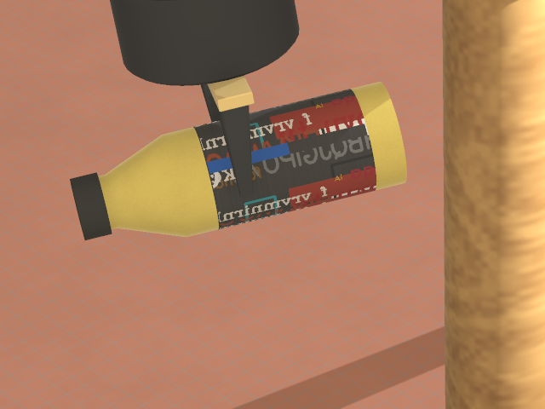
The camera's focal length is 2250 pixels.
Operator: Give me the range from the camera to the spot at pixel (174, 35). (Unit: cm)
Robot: 99 cm
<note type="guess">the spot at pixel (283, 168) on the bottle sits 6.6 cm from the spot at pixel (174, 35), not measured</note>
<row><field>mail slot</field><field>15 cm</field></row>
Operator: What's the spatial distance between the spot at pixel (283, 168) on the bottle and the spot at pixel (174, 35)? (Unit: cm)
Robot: 9.3 cm
